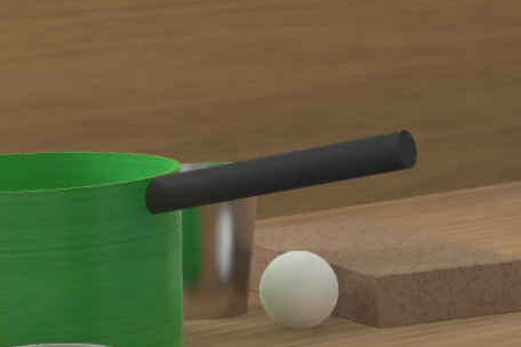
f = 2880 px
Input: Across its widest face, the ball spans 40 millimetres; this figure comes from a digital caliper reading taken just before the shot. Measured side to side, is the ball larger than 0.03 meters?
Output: Yes
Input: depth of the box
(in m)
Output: 1.49
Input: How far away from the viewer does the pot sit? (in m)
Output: 1.37
